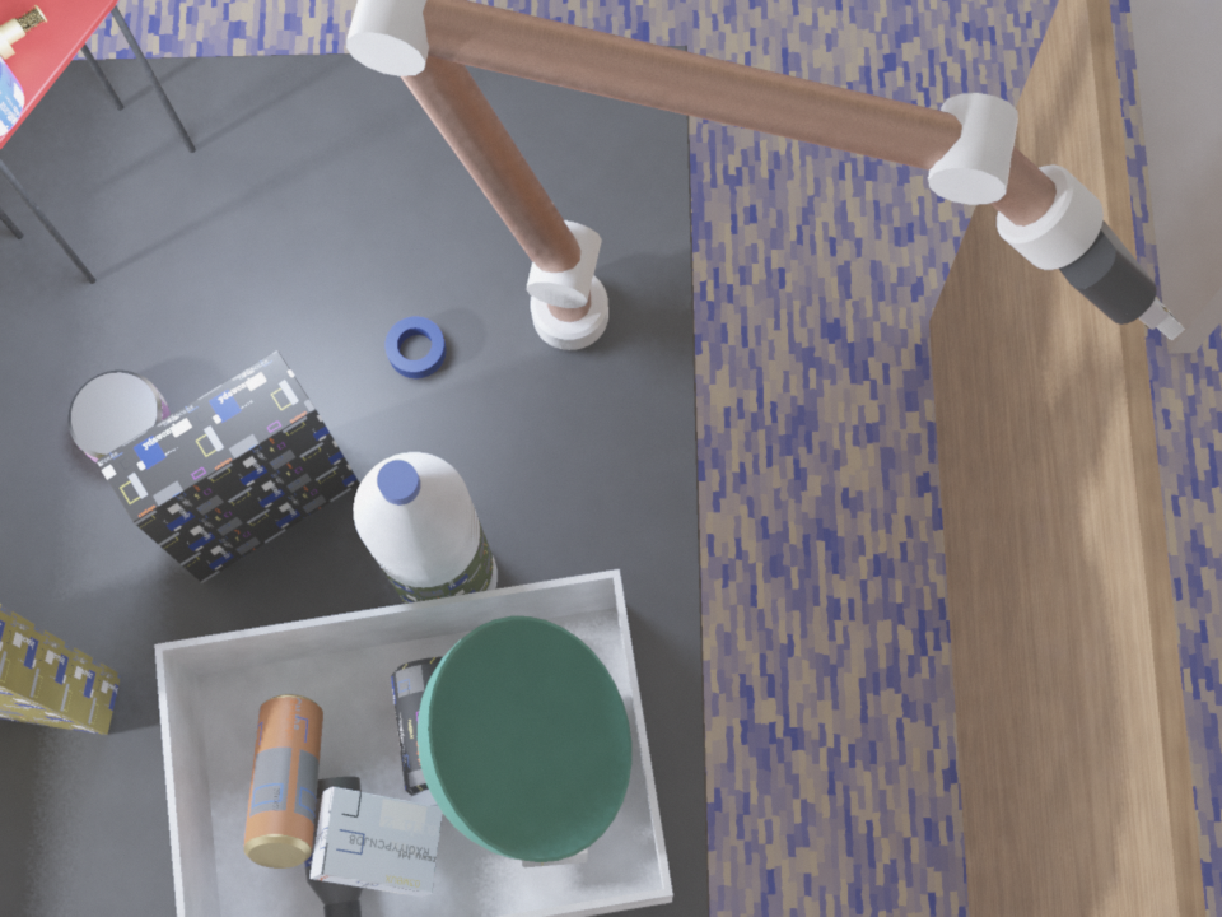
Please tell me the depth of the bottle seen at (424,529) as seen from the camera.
4.2 feet.
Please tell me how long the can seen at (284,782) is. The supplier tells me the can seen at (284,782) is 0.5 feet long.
0.5 feet.
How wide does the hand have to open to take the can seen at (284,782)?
0.2 feet.
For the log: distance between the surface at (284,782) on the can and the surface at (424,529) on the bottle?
0.9 feet.
